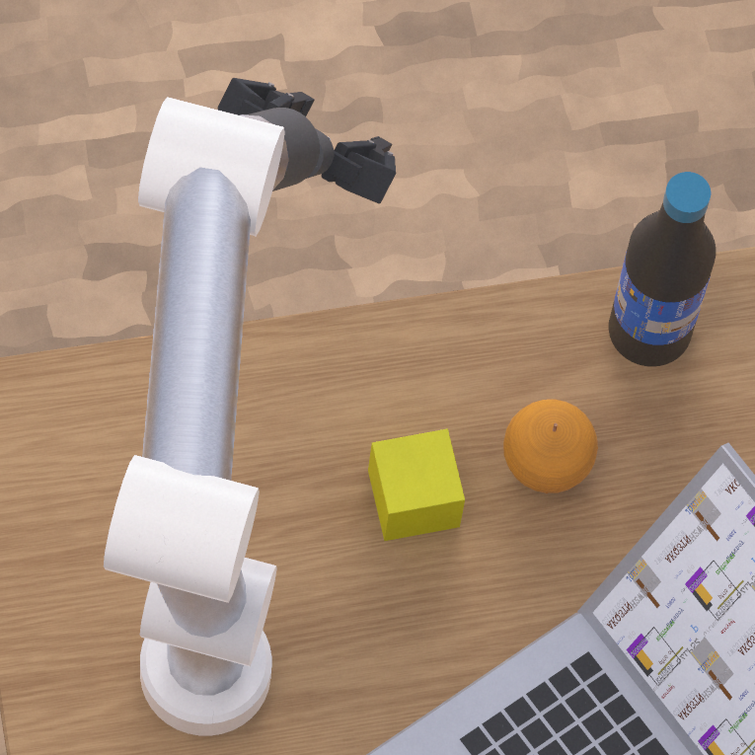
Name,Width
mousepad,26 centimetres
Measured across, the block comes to 6 centimetres.
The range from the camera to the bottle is 291 centimetres.
